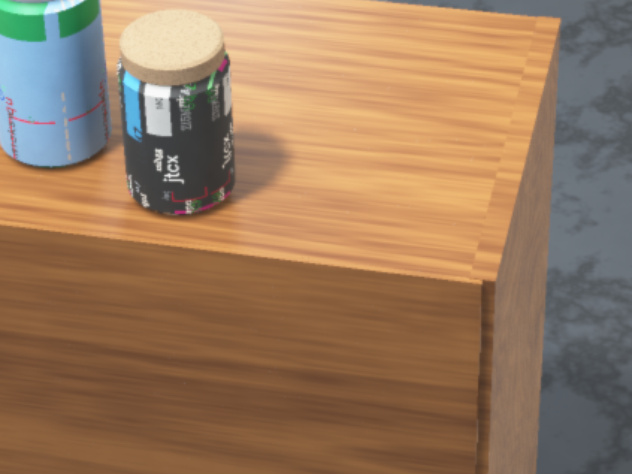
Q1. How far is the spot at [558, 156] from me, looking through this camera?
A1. 2.39 meters

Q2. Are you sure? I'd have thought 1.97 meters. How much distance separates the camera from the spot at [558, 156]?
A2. 2.39 meters

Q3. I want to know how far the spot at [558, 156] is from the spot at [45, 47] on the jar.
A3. 0.97 meters

